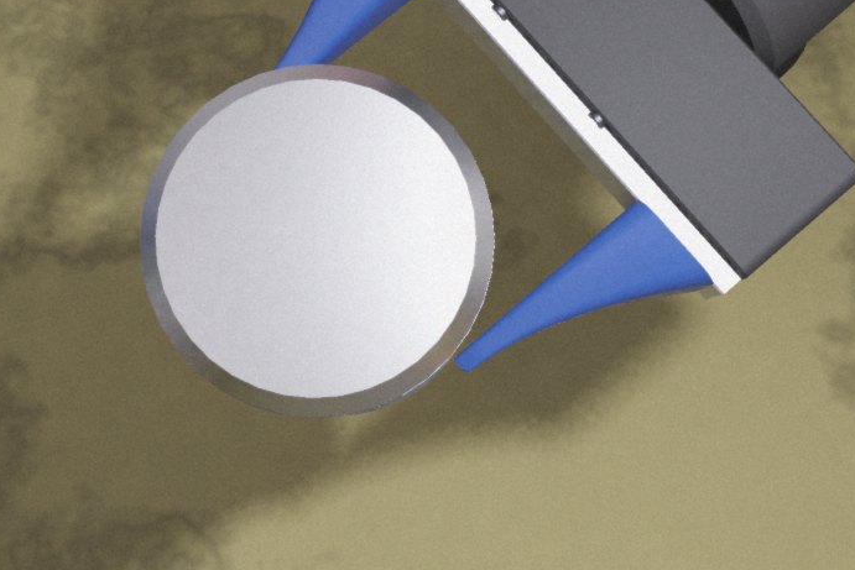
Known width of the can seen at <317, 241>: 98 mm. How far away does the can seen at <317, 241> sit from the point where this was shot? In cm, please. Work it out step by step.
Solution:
Real size ≈ 9.8 cm (from the question)
Opposite edges: (157, 165), (475, 315)
Size in the image = √((475 - 157)² + (315 - 165)²) = 352 px
Focal length ≈ 1630 px
Distance from the camera = focal length · real size / size in the image = 1630 · 9.8 / 352 = 45.4 cm
